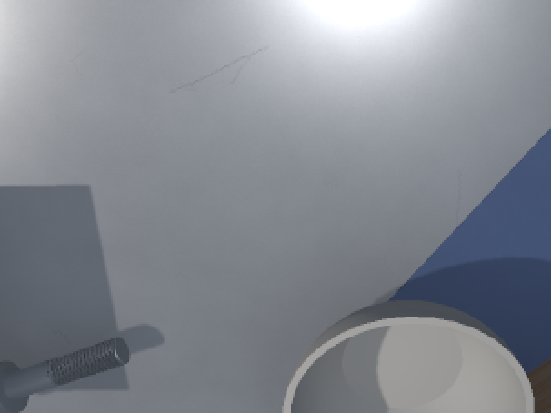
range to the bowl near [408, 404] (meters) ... 0.346
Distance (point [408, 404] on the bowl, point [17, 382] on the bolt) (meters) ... 0.166
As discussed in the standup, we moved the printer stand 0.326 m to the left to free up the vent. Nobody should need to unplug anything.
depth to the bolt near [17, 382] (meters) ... 0.339
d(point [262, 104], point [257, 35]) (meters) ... 0.024
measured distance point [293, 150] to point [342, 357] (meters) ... 0.095
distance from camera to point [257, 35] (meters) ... 0.28
